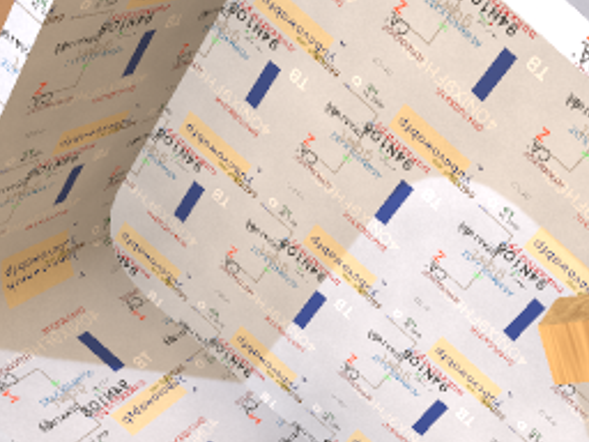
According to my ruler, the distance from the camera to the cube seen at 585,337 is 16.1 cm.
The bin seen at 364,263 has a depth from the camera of 19.8 cm.
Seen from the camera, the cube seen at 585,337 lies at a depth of 16.1 cm.
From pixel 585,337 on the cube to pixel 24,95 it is 10.4 cm.
